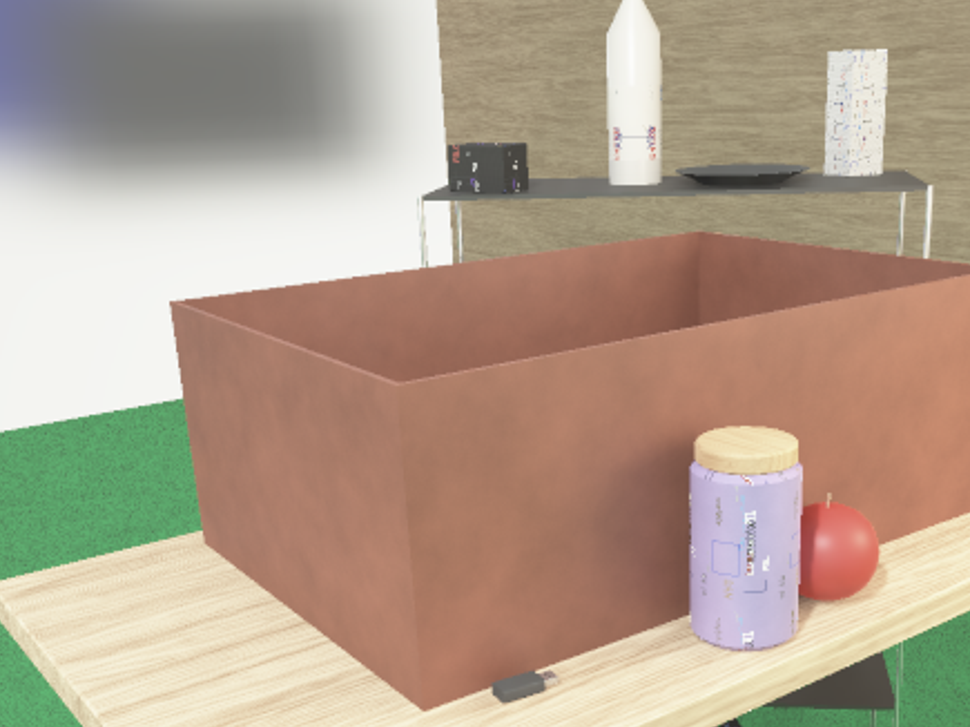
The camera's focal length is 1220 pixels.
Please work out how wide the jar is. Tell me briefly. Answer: Around 7.4cm, I'd say.
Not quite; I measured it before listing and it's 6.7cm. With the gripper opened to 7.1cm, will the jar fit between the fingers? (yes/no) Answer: Yes.
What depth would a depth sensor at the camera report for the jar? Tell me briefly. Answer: 75.2cm from the camera.
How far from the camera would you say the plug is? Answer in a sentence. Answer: The camera is 73.3cm from the plug.
